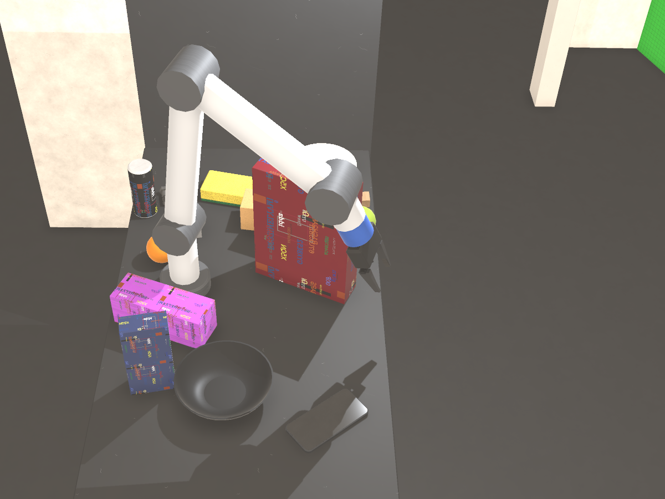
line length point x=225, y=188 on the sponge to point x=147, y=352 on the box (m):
0.6
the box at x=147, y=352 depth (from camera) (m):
1.6
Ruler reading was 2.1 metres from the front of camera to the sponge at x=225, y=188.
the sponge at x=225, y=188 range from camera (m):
2.1
